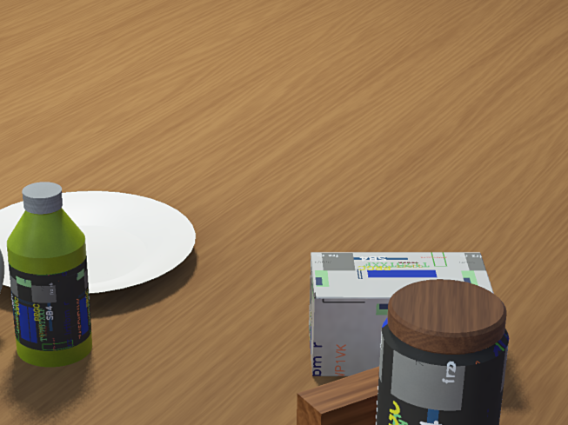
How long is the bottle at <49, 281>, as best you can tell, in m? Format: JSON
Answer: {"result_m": 0.146}
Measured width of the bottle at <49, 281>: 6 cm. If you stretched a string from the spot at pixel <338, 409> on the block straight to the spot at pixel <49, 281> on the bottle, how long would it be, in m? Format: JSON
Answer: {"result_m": 0.245}
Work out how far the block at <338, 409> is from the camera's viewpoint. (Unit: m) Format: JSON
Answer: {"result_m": 0.943}
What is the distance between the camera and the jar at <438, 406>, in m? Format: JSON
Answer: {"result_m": 0.809}
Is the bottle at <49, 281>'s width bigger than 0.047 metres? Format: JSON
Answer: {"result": true}
